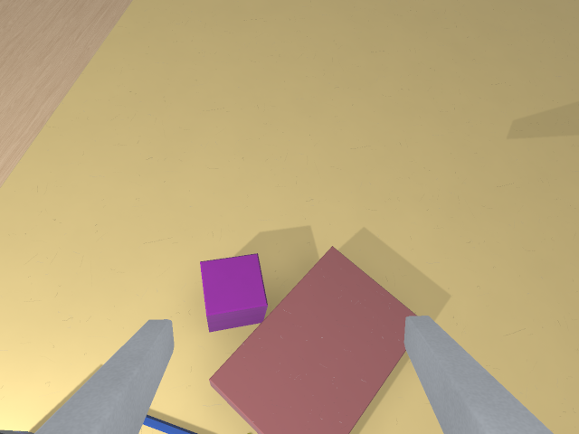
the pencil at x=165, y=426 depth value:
33 cm
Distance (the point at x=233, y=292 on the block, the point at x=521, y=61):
60 cm
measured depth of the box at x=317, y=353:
34 cm
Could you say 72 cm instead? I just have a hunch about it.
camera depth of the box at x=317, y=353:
34 cm
